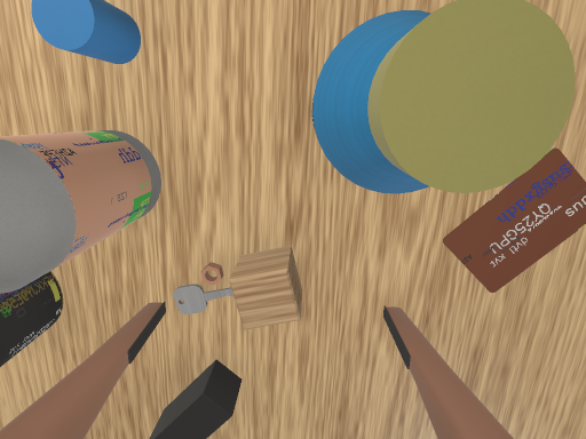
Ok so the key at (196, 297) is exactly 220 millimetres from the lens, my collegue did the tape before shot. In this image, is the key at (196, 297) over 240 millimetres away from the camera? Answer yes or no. no
